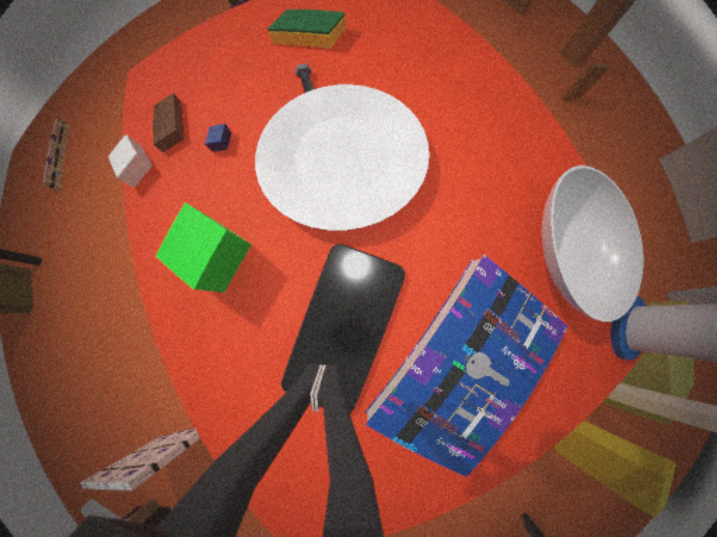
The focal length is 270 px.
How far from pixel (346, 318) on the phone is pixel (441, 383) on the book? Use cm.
The distance is about 10.5 cm.

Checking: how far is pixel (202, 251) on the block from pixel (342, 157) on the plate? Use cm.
They're about 16.8 cm apart.

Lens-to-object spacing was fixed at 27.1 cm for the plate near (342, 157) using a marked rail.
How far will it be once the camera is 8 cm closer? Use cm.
That would be 19.1 cm.

